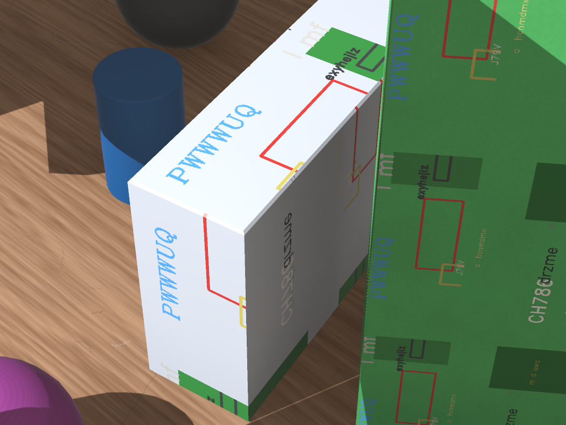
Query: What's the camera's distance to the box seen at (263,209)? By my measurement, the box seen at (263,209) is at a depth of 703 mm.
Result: 703 mm.
